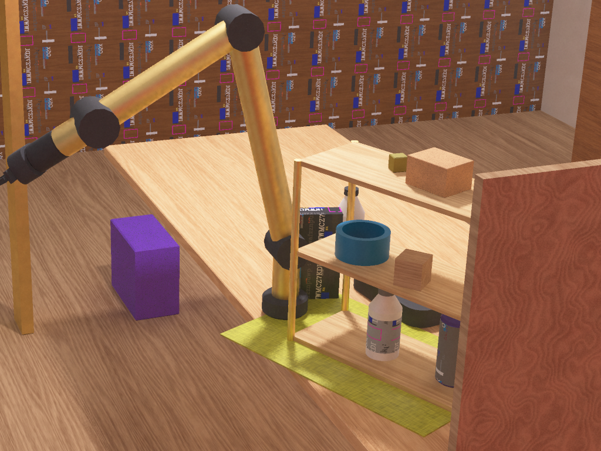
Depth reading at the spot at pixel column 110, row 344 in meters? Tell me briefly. Somewhere near 3.66 m.
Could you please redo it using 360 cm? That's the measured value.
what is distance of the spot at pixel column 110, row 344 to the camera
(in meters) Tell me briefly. 3.6 m.
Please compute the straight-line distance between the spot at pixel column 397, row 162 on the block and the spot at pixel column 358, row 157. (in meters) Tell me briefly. 0.09 m
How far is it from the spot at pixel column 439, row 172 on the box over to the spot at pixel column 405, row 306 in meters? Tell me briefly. Straight line: 0.42 m.
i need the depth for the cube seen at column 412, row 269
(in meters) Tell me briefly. 2.04 m.
